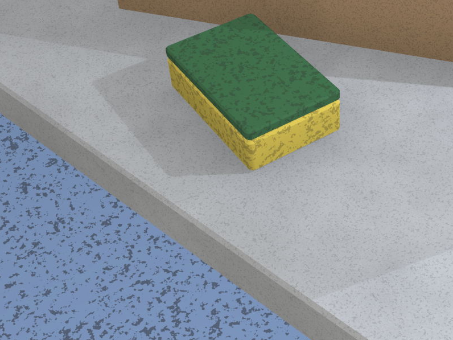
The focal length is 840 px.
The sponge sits 16.7 inches from the camera.
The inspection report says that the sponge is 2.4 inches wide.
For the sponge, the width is 2.4 inches.
